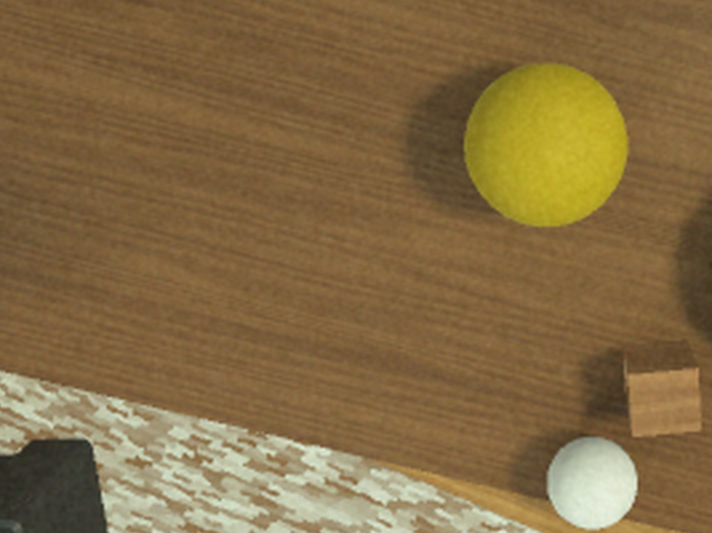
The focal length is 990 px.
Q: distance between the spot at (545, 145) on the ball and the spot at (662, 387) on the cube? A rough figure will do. 13 cm
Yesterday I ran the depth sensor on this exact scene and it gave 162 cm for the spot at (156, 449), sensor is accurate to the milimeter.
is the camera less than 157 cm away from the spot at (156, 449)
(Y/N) N
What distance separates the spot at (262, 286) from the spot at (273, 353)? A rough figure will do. 4 cm
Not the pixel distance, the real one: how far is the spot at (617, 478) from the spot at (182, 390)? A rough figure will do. 23 cm
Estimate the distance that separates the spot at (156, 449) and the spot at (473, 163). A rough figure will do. 130 cm
